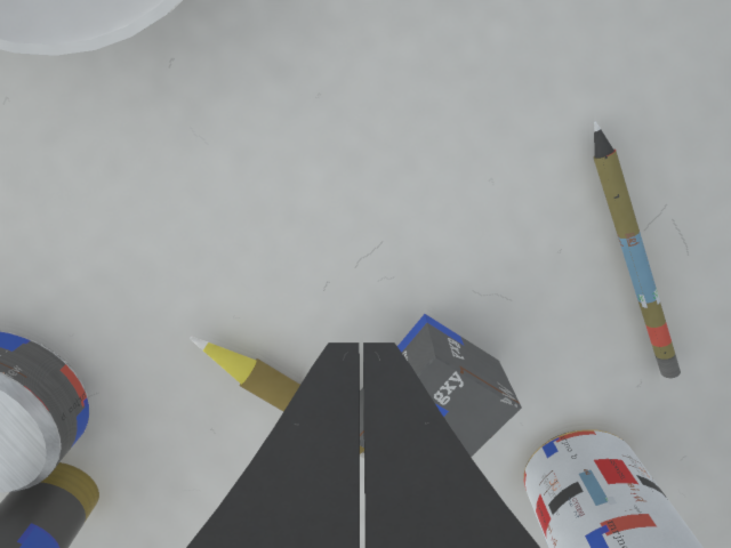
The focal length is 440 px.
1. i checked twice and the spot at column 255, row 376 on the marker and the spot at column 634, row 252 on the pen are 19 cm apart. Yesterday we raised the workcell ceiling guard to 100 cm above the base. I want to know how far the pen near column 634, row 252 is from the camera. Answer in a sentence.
Measured from the camera, the pen near column 634, row 252 is 20.3 cm away.
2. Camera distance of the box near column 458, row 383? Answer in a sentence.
The camera sees the box near column 458, row 383 at a depth of 19.4 cm.
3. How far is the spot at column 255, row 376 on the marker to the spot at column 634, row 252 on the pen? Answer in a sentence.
Taking depth into account, the spot at column 255, row 376 on the marker and the spot at column 634, row 252 on the pen are 19 cm apart.
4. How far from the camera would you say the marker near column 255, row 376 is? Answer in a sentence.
The z-distance from the camera to the marker near column 255, row 376 is 22.3 cm.
